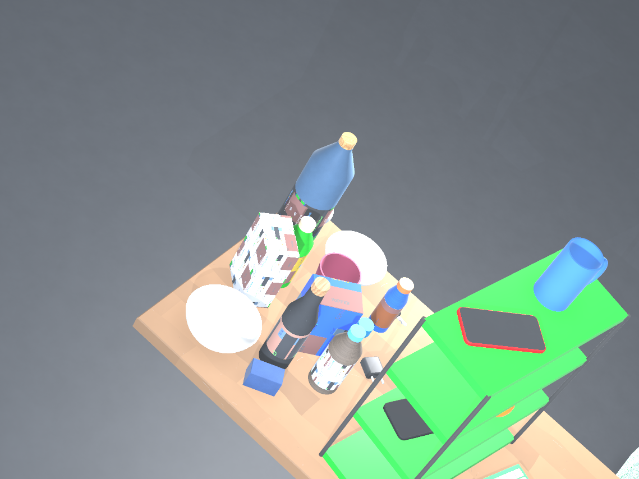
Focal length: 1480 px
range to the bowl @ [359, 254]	9.7 ft
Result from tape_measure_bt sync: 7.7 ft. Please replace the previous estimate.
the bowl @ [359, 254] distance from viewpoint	7.7 ft
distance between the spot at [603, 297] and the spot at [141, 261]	4.1 ft
